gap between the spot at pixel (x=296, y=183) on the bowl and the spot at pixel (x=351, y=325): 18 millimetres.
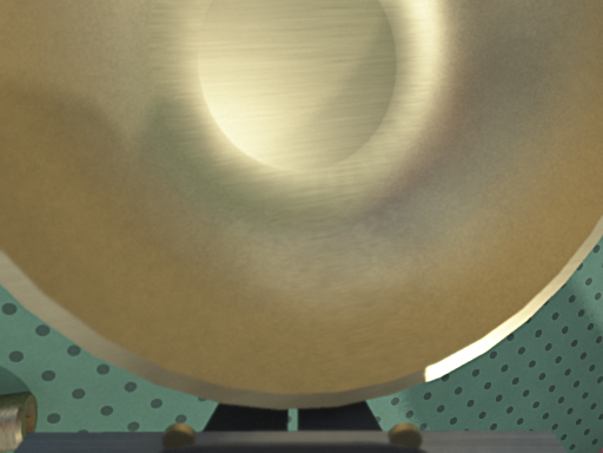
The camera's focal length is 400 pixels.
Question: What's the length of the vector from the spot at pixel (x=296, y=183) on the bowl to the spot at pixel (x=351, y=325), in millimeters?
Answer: 18 millimetres.

